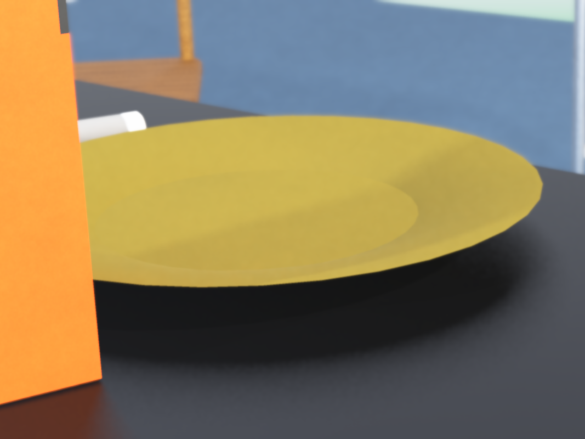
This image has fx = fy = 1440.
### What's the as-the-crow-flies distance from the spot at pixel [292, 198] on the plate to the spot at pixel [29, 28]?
About 19.8 cm

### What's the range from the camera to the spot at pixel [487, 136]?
About 402.5 cm

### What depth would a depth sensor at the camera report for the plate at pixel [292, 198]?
About 55.8 cm

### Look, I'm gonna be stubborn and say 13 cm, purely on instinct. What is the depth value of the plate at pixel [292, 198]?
About 55.8 cm

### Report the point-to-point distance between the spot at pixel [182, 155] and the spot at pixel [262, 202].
About 6.3 cm

